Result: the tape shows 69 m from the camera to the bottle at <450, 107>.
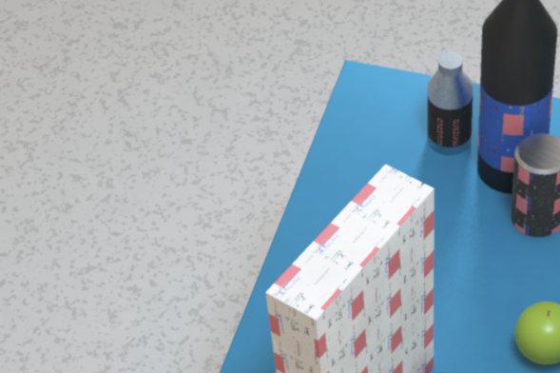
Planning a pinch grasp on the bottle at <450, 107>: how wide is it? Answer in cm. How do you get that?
69 m can't be right, so I'll go by the picture.
Depth ≈ 197.7 cm
Edge pixels: (427, 103), (472, 103)
Size in pixels = 472 - 427 = 45 px
Focal length ≈ 1590 px
True size = depth * size in pixels / focal length = 197.7 * 45 / 1590 = 5.6 cm
